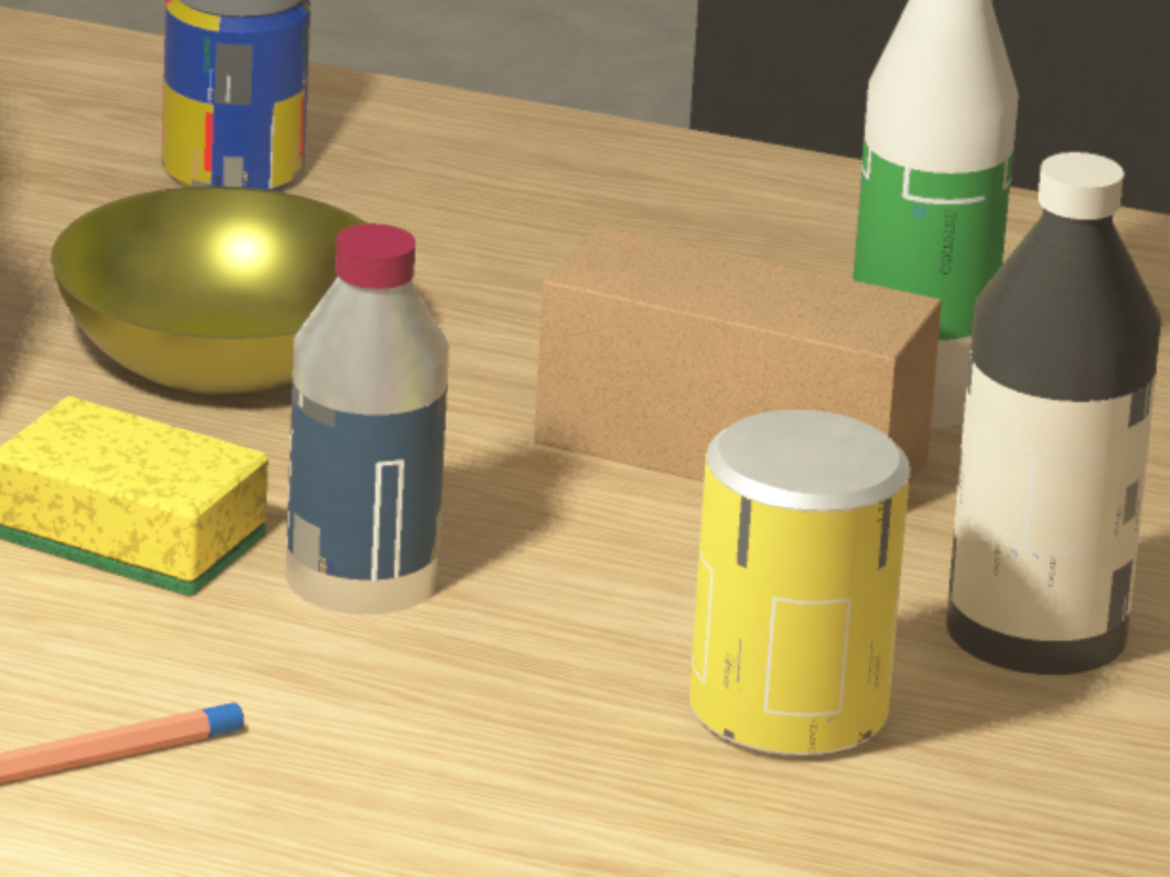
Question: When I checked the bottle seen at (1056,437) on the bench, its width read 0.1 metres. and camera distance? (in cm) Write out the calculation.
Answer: True size = 10.0 cm (your figure)
Opposite edges: (966, 404), (1150, 422)
Size in the image = sqrt((1150 - 966)^2 + (422 - 404)^2) = 185 px
Focal length ≈ 5840 px
Distance = focal length * true size / size in the image = 5840 * 10.0 / 185 = 315.7 cm
